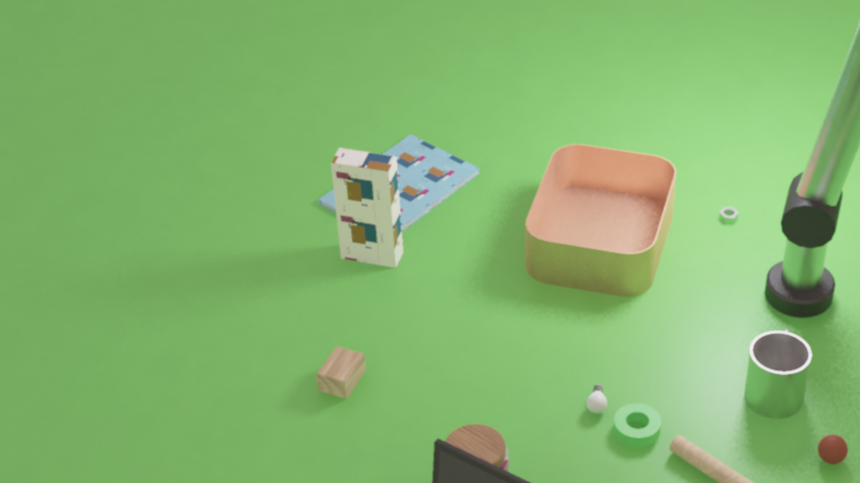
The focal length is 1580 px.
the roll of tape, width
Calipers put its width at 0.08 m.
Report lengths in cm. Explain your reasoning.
Actual size ≈ 8.0 cm (as stated)
There's nothing to calculate: the width is 8.0 cm.
